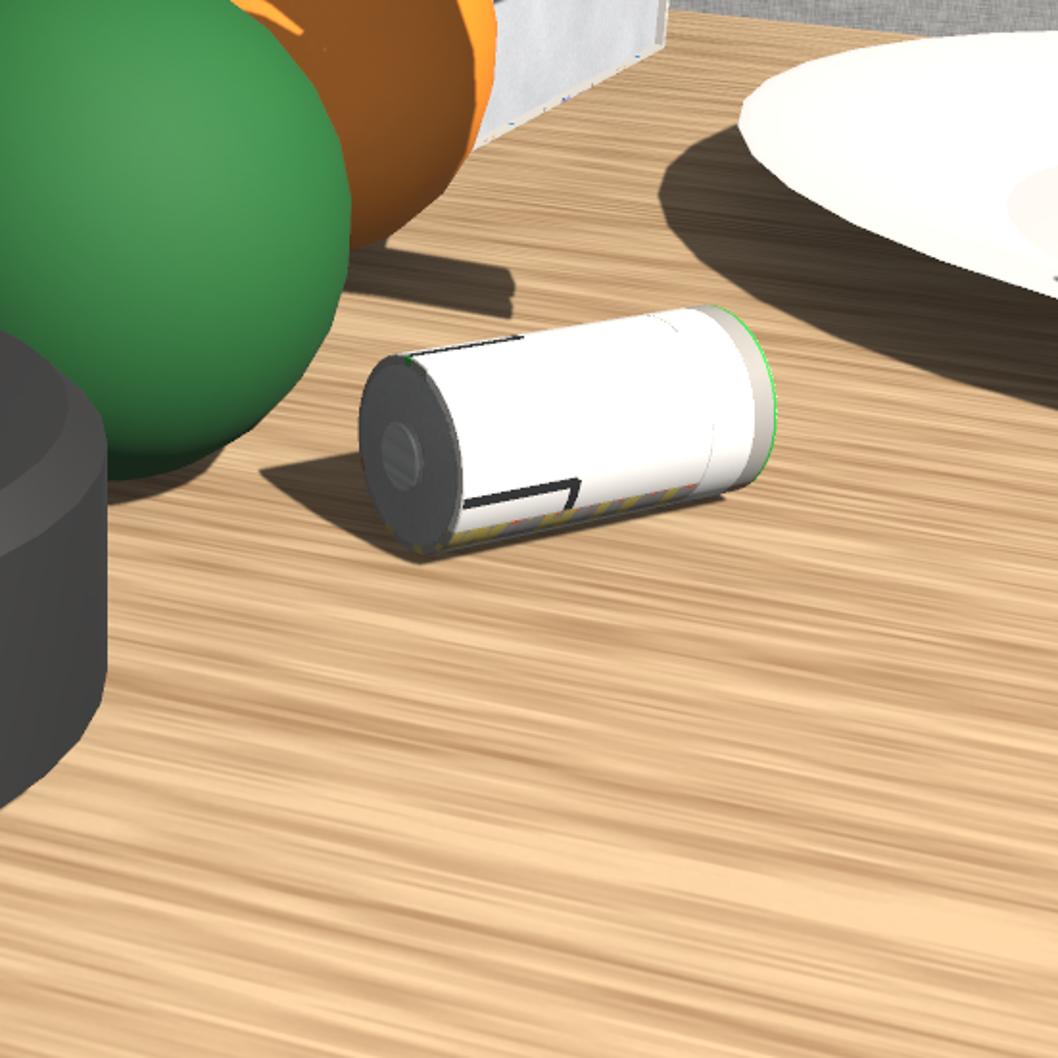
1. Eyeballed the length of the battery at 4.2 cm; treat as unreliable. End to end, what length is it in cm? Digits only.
5.5
